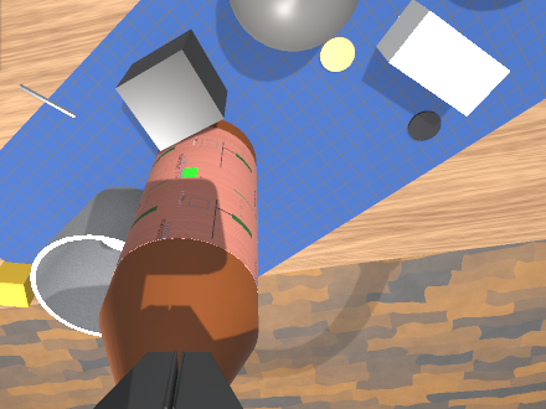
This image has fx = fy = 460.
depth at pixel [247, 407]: 178.5 cm
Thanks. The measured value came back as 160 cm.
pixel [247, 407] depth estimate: 160 cm
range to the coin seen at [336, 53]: 25.4 cm
